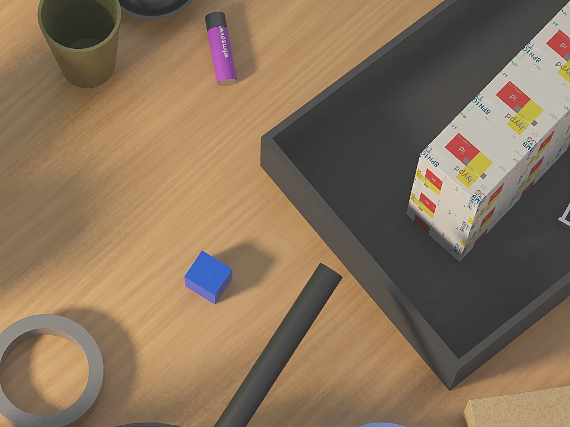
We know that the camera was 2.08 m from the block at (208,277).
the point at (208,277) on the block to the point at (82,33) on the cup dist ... 0.28 m.
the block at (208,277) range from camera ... 2.08 m.
